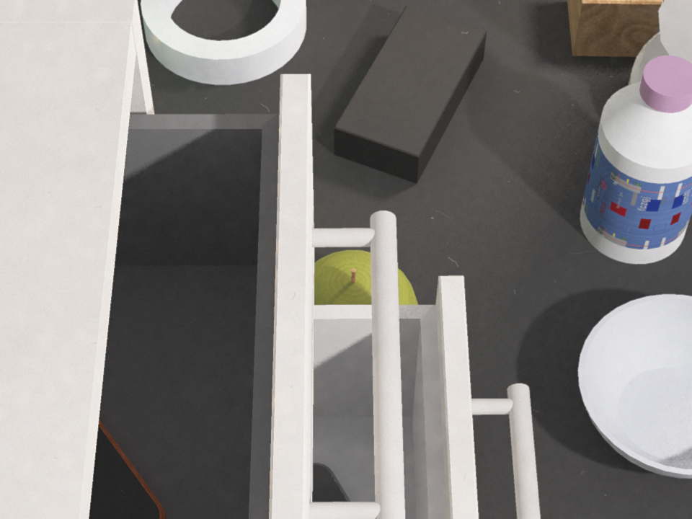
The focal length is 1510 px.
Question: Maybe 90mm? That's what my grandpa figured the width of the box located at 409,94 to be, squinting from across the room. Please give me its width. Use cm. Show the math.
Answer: Depth ≈ 94.9 cm
Edges: (368, 70), (453, 116)
Apparent span = √((453 − 368)² + (116 − 70)²) = 97 px
Actual span = depth × apparent span / focal length = 94.9 × 97 / 1510 = 6.1 cm
